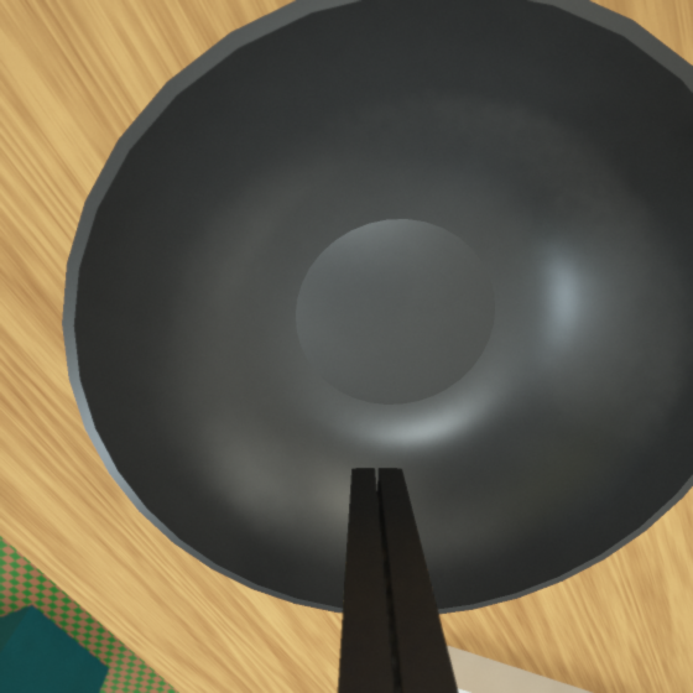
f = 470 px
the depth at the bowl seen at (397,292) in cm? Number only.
17.7

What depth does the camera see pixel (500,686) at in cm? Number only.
27

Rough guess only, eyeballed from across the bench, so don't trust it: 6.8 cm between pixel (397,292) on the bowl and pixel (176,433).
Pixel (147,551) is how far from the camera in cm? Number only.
24.1

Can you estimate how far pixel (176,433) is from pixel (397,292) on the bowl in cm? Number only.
9.6

